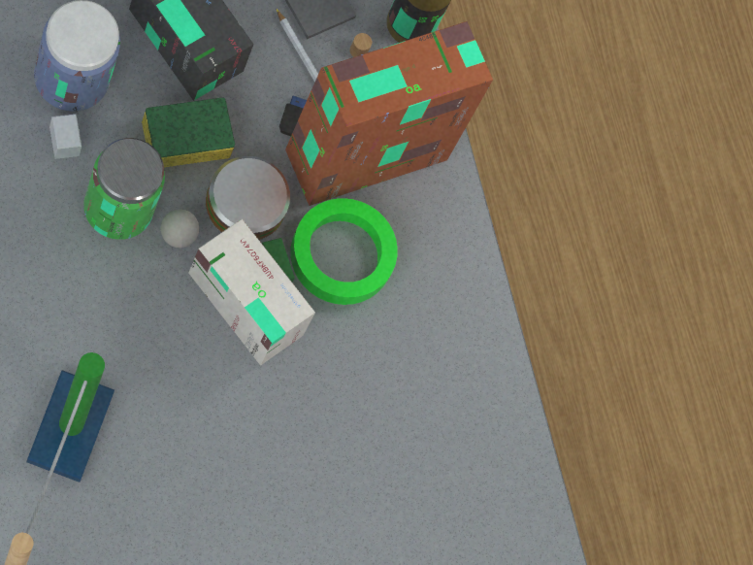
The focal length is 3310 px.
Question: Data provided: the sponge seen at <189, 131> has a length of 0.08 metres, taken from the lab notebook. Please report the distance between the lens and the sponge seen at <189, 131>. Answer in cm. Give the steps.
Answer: Actual size ≈ 8.0 cm (as stated)
Endpoints: (146, 138), (231, 126)
Apparent size = sqrt((231 - 146)^2 + (138 - 126)^2) = 86 px
Depth = focal length * actual size / apparent size = 3310 * 8.0 / 86 = 307.9 cm
